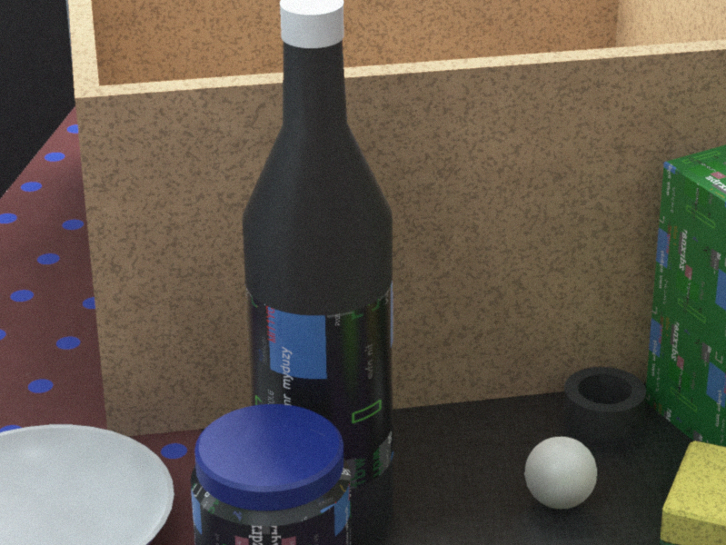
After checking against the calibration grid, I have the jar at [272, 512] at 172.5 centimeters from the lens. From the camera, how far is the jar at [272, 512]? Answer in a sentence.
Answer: The depth is 172.5 centimeters.
